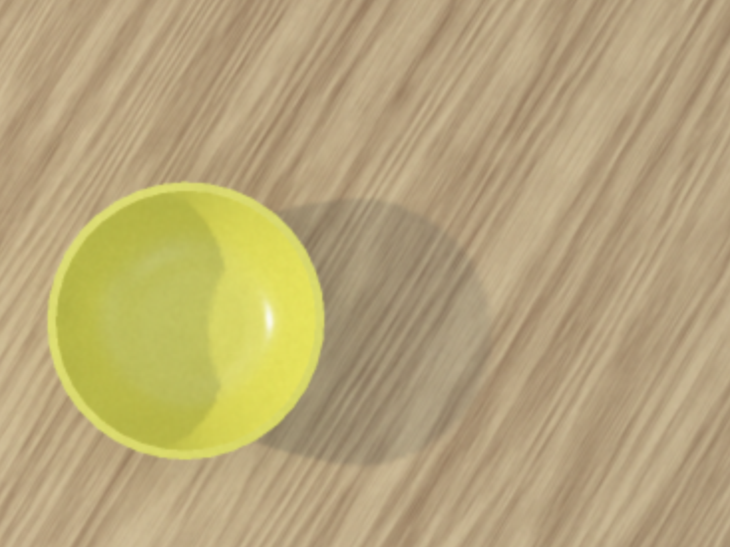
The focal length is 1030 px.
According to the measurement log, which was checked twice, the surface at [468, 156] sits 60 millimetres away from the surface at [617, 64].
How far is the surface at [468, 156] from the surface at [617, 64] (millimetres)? 60 millimetres.
